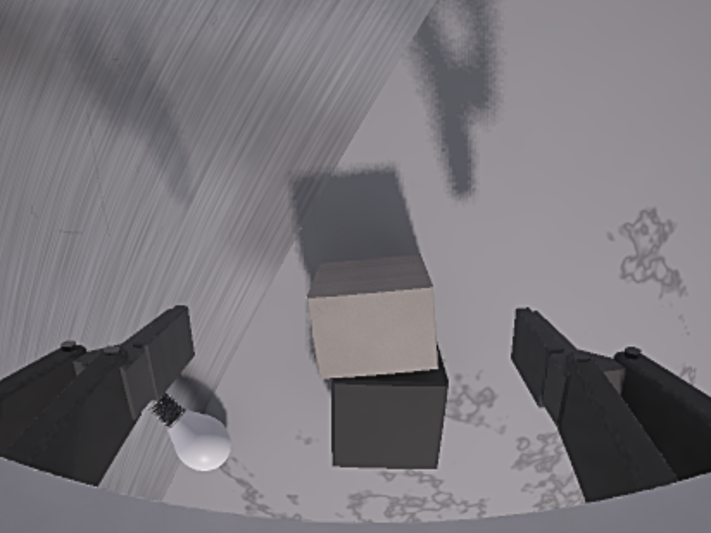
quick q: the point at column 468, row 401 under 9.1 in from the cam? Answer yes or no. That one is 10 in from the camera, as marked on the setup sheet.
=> No.
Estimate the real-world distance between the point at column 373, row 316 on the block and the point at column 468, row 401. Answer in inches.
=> 4.2
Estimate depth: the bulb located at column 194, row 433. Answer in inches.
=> 9.3
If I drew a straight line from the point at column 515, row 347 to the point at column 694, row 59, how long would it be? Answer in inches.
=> 7.8
